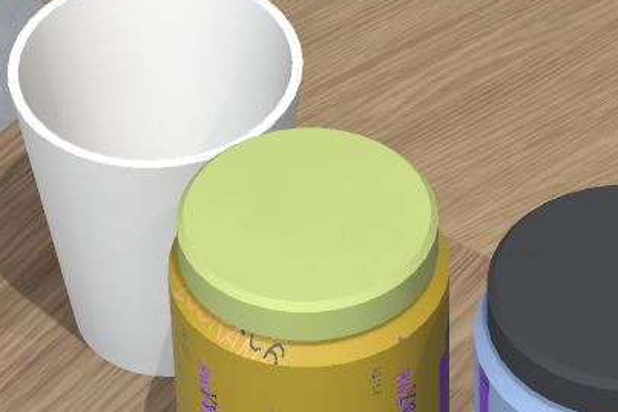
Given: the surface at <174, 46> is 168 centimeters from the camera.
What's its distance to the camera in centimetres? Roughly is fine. 168
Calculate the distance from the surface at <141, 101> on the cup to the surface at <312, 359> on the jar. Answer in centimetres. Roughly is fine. 23
